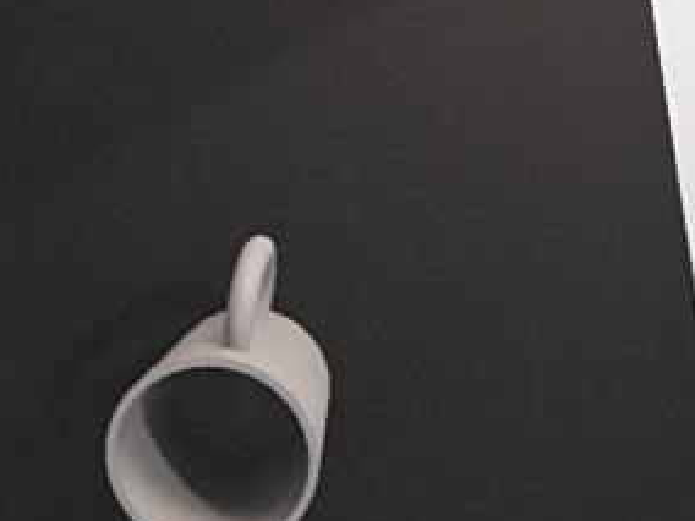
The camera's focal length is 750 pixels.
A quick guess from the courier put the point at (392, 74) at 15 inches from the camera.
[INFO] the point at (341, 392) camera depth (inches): 13.1
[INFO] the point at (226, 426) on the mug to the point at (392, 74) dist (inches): 6.6
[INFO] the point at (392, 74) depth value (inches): 12.5
